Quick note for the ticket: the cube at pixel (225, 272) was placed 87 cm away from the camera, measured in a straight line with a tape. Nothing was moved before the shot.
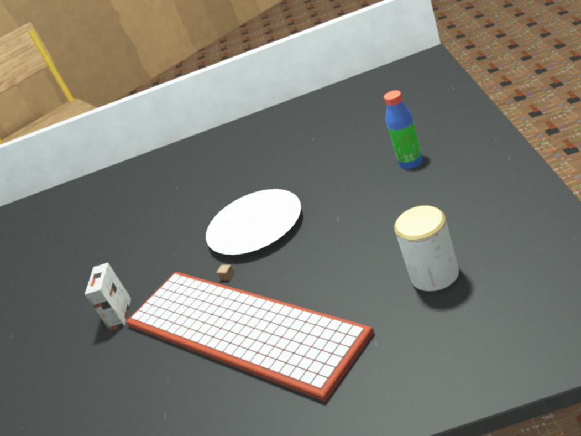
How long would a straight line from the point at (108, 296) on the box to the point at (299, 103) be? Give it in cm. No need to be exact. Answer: Roughly 53 cm.
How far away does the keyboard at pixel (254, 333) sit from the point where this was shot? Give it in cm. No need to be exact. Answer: Roughly 76 cm.
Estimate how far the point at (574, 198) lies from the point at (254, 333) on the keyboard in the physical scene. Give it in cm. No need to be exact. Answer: Roughly 40 cm.
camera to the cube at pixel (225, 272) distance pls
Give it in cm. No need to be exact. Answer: 87 cm.
